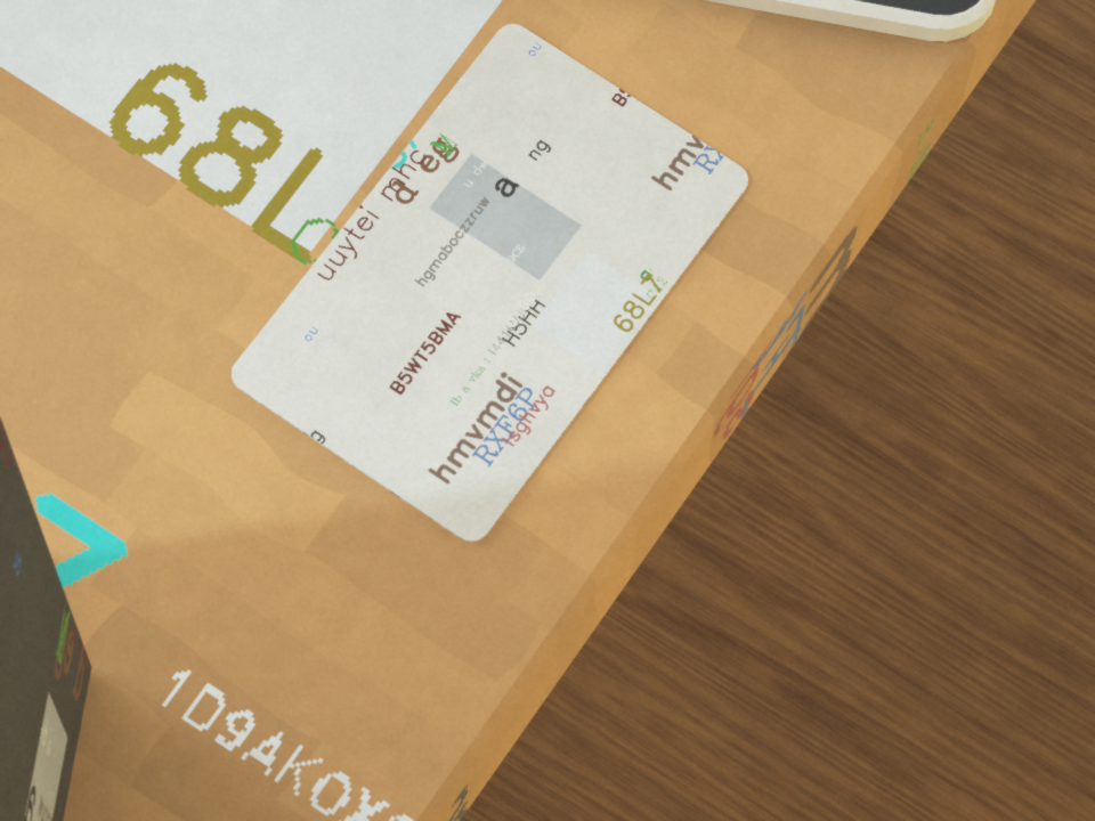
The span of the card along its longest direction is 3.4 inches.
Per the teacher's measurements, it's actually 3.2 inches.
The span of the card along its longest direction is 3.2 inches.
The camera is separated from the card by 23.5 inches.
